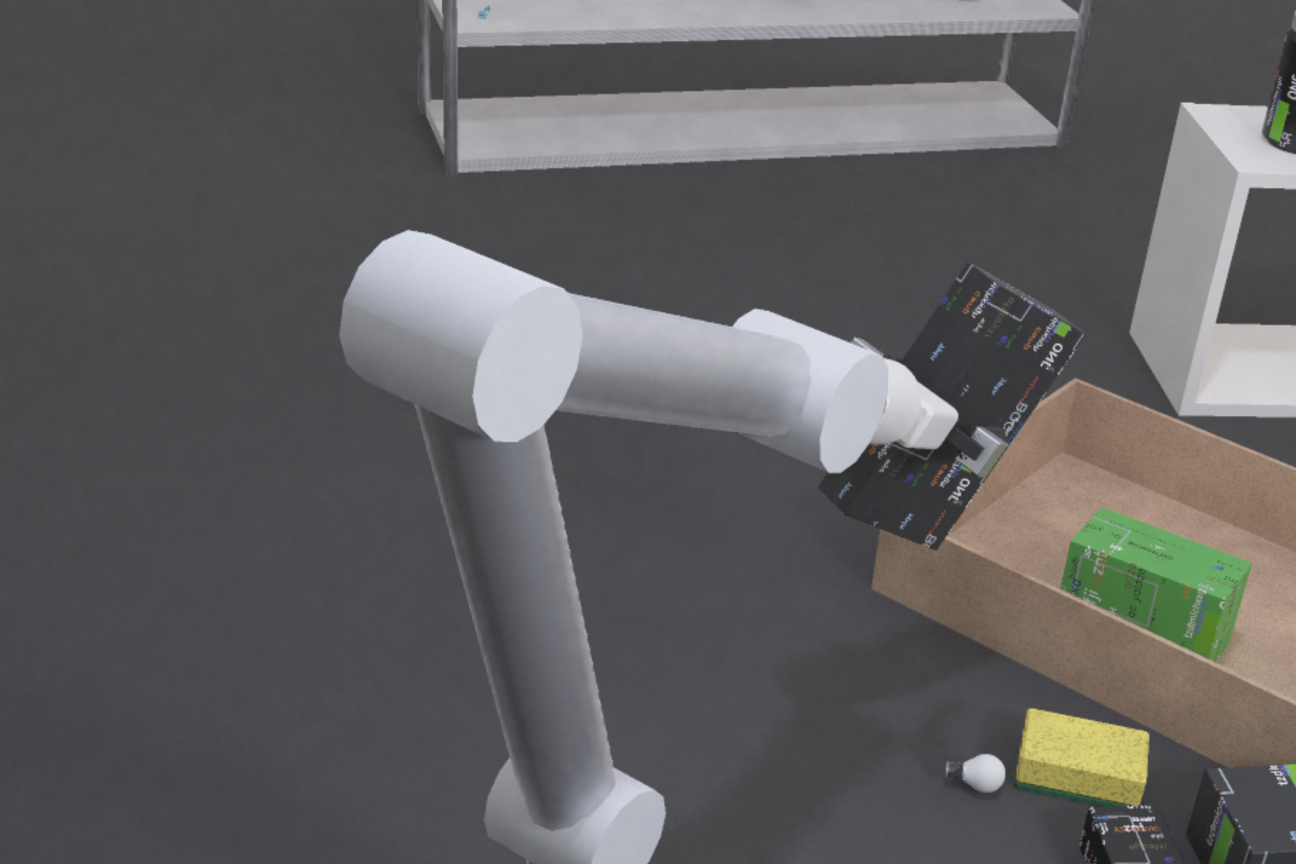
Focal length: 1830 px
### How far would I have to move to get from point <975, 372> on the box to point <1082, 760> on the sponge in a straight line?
11 inches

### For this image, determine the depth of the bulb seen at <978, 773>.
48.9 inches

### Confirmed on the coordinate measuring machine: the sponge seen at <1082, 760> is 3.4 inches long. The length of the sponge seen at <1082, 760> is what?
3.4 inches

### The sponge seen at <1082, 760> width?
2.4 inches

